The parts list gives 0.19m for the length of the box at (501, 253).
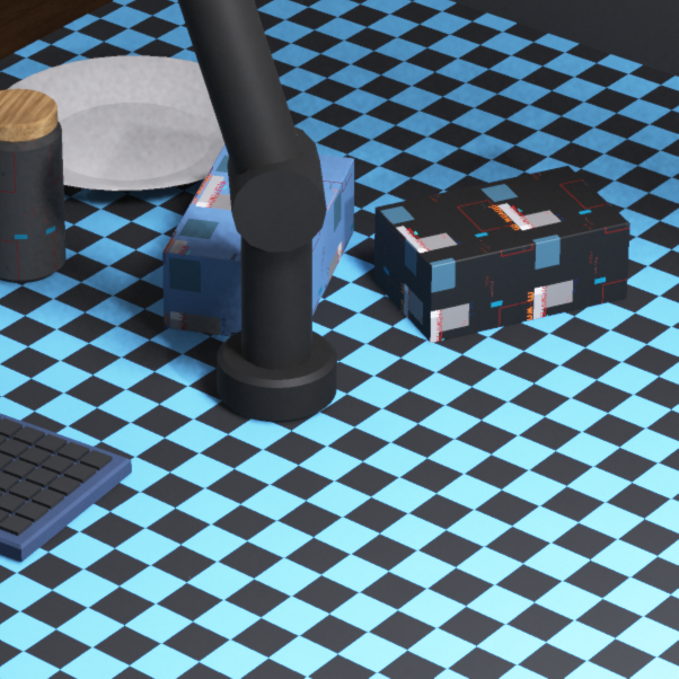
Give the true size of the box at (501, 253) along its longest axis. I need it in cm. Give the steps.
Real size ~ 19.0 cm (your figure)
Answer: 19.0 cm
